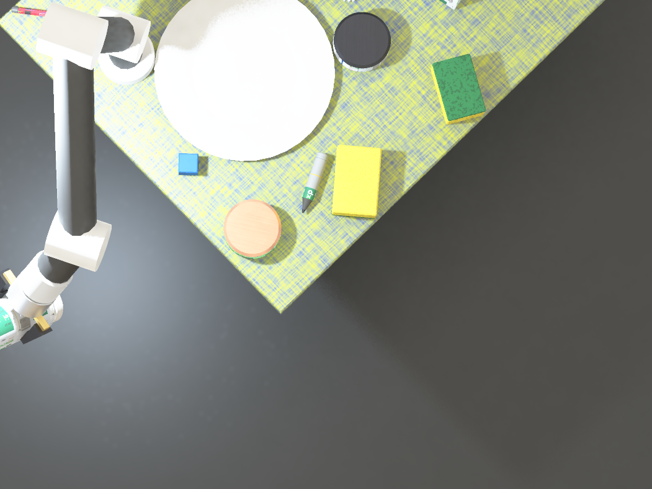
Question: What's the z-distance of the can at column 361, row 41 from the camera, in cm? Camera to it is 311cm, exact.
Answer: It's 311cm away.

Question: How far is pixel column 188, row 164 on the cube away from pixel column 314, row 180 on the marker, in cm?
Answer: 19cm

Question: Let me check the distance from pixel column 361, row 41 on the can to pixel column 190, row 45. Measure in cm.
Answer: 26cm

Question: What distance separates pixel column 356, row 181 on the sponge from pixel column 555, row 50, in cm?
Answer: It comes to 84cm.

